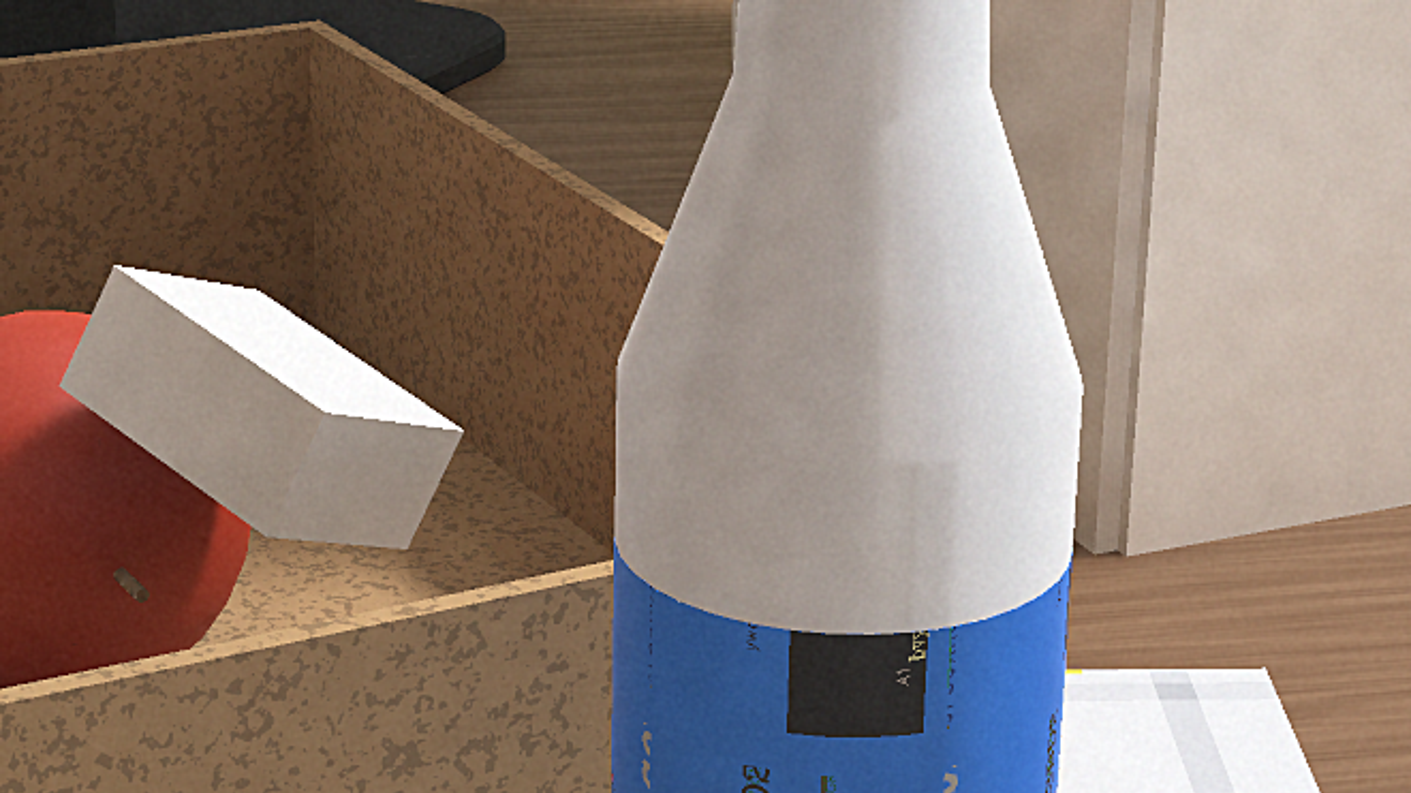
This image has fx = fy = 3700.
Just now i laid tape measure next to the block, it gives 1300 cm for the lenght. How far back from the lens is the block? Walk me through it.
1300 cm can't be right, so I'll go by the picture.
Physical span ~ 6.5 cm
Endpoints: (99, 302), (419, 520)
Apparent span = sqrt((419 - 99)**2 + (520 - 302)**2) = 387 px
Depth = focal length * physical span / apparent span = 3700 * 6.5 / 387 = 62.1 cm
